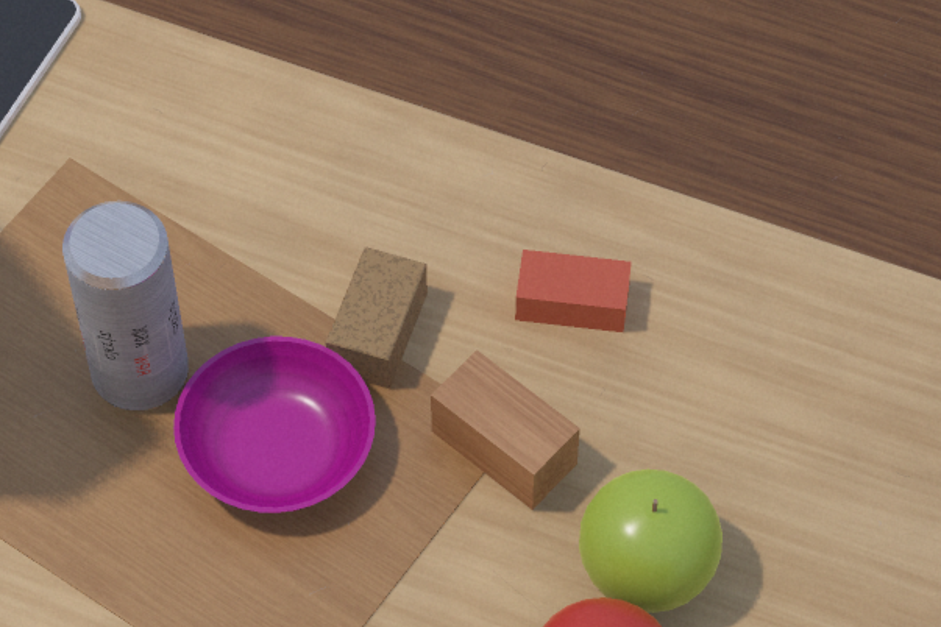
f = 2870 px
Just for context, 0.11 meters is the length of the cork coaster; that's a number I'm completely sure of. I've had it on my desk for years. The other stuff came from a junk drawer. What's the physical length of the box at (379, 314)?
I make the box at (379, 314) about 0.07 meters.
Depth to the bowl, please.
Roughly 1.54 meters from the viewpoint.
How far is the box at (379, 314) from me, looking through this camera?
1.55 meters or so.
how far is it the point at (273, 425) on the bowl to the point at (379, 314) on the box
They're about 0.08 meters apart.
